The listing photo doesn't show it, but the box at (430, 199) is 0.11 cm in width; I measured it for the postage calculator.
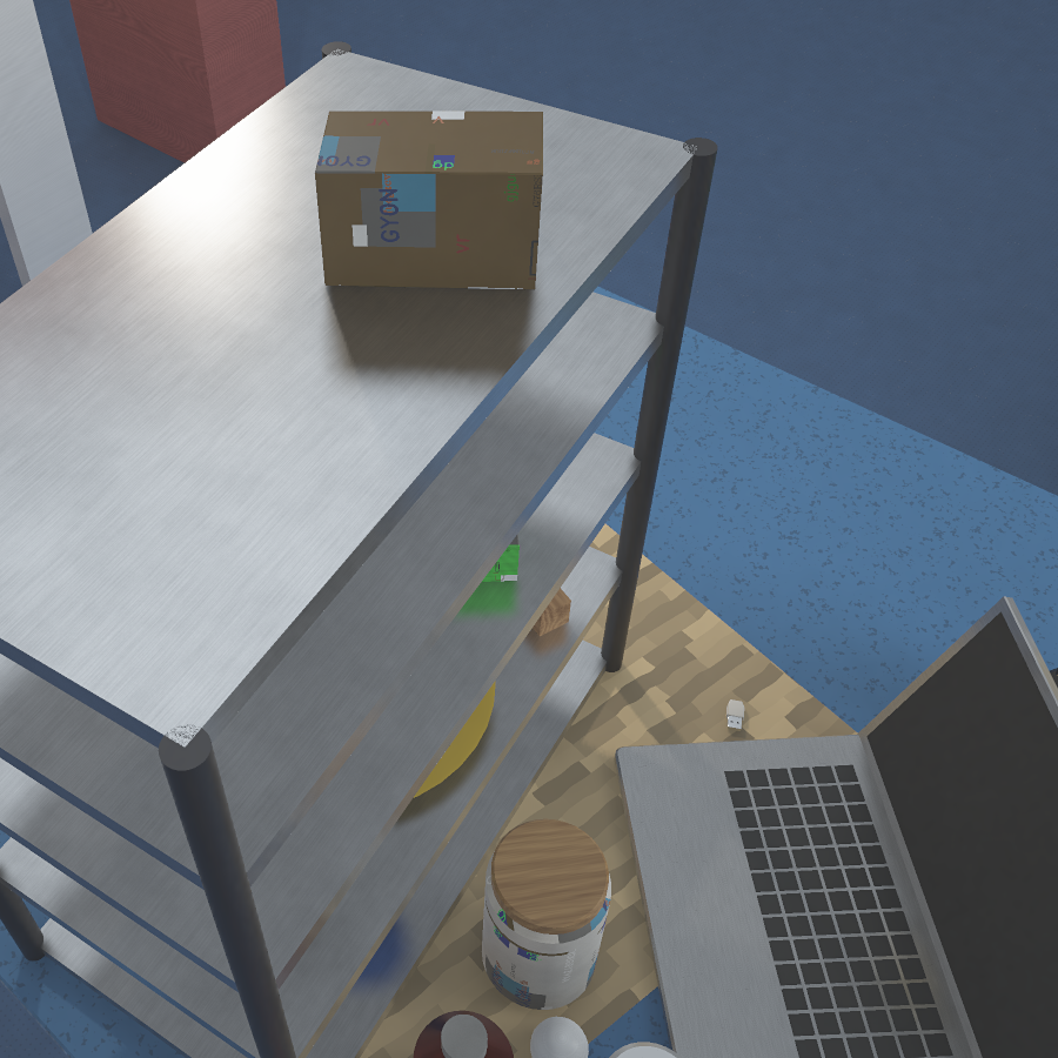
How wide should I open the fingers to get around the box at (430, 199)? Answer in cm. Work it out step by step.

0.11 cm can't be right, so I'll go by the picture.
Depth ≈ 62.3 cm
Opposite edges: (317, 198), (539, 200)
Size in the image = sqrt((539 - 317)^2 + (200 - 198)^2) = 222 px
Focal length ≈ 1210 px
Physical size = depth * size in the image / focal length = 62.3 * 222 / 1210 = 11.4 cm
